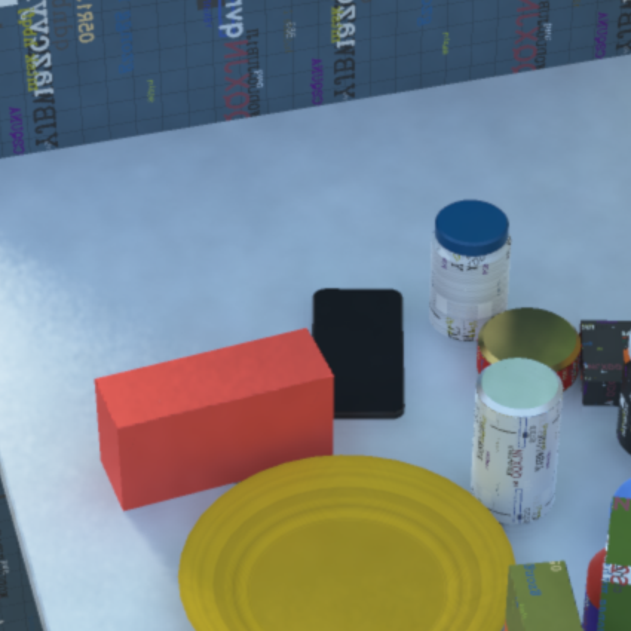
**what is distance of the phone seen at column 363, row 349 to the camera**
approx. 2.17 meters

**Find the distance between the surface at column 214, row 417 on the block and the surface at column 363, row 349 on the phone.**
approx. 0.21 meters

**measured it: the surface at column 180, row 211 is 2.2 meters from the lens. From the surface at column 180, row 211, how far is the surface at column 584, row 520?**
approx. 0.48 meters

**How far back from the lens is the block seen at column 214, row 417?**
approx. 1.9 meters

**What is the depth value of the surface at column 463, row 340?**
approx. 2.07 meters

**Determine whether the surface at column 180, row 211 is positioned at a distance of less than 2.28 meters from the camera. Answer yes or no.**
yes

